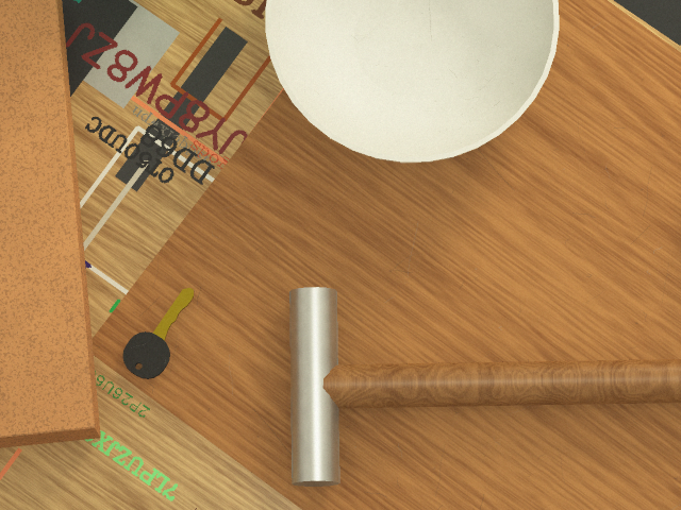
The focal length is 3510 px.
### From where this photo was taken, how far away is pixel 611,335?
roughly 2 meters

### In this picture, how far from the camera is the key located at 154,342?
roughly 2 meters

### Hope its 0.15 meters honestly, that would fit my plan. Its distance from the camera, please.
roughly 2 meters

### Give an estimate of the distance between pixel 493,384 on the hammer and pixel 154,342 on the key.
roughly 0.19 meters

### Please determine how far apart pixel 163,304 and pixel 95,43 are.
roughly 0.16 meters

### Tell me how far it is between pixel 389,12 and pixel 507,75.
roughly 0.08 meters

